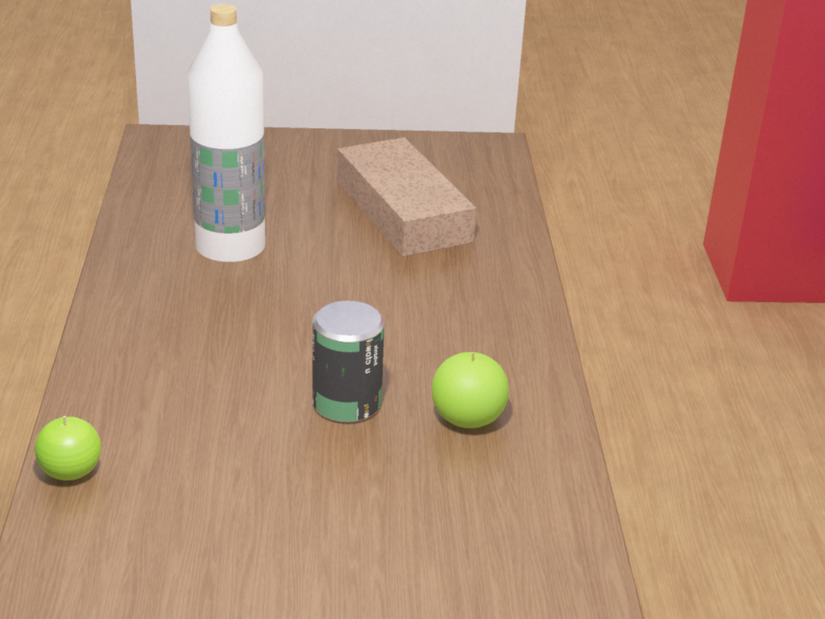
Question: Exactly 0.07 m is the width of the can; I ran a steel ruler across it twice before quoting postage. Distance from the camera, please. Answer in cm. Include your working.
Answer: True span ≈ 7.0 cm (as stated)
Edges: (313, 361), (383, 362)
Apparent span = √((383 − 313)² + (362 − 361)²) = 70 px
Focal length ≈ 1400 px
Distance from the camera = focal length × true span ÷ apparent span = 1400 × 7.0 ÷ 70 = 140.0 cm
